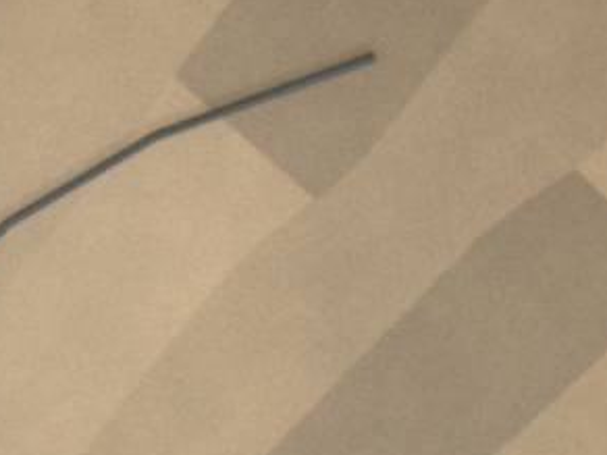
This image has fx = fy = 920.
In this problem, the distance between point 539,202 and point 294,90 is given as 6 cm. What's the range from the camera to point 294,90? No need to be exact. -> 20 cm
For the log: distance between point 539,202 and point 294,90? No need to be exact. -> 6 cm
